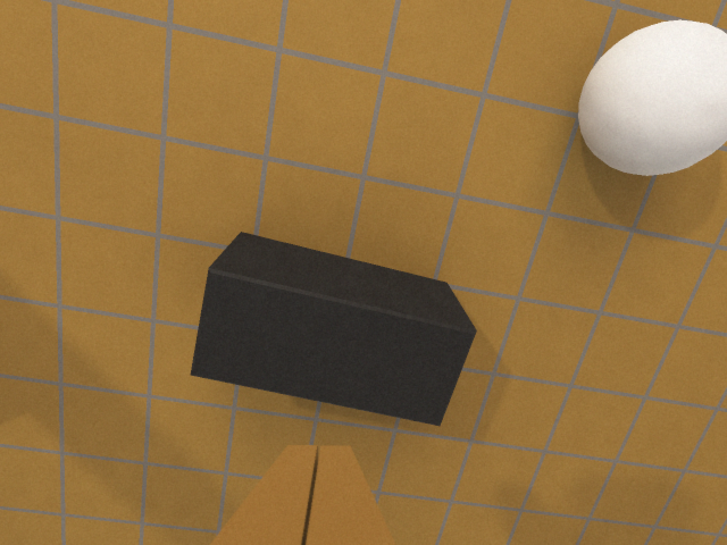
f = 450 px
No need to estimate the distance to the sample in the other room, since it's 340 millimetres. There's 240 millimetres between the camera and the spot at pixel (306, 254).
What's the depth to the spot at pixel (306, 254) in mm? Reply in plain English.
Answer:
The camera is 240 millimetres from the spot at pixel (306, 254).
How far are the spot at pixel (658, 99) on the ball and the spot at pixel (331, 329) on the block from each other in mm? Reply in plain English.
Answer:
Straight line: 162 millimetres.
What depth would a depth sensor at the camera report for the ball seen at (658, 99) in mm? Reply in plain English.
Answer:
The depth is 178 millimetres.
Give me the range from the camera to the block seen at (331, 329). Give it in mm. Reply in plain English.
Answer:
It's 199 millimetres away.
